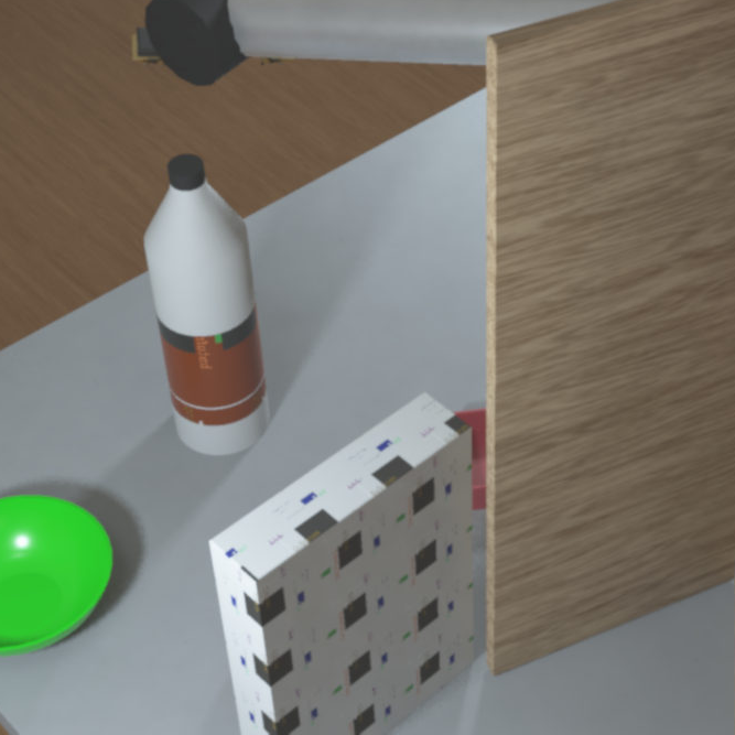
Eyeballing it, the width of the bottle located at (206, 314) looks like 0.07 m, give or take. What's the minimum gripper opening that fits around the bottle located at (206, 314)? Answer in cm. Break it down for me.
Distance ≈ 158.2 cm
Edges: (156, 312), (254, 296)
Span in pixels = sqrt((254 - 156)^2 + (312 - 296)^2) = 99 px
Focal length ≈ 1810 px
True span = distance * span in pixels / focal length = 158.2 * 99 / 1810 = 8.7 cm
